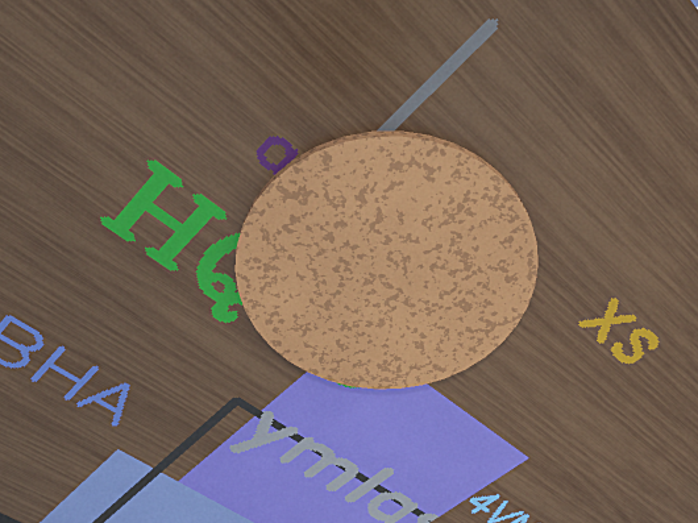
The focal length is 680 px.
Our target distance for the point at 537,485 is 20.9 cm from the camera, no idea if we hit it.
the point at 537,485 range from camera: 26.7 cm
